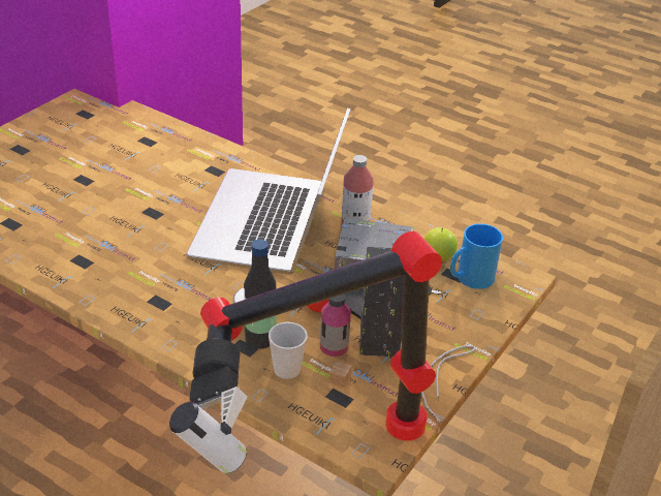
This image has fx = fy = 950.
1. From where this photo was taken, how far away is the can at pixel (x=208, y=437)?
roughly 141cm
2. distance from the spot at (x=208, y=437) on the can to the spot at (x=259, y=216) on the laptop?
roughly 80cm
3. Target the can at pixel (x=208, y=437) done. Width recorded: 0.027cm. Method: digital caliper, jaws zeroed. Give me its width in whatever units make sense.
Roughly 5cm. The 0.027cm figure must have the wrong number or unit.
